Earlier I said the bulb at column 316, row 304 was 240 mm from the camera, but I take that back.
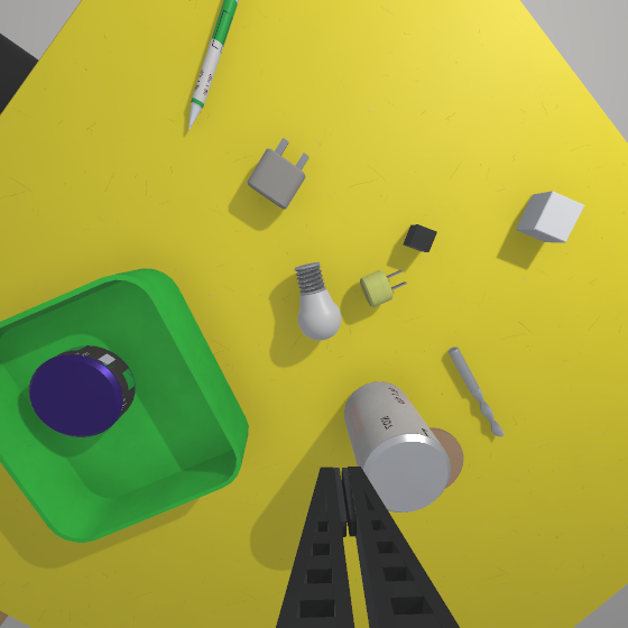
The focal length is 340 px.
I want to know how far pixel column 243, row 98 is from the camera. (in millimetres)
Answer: 310 mm
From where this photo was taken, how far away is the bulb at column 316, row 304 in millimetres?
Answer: 317 mm
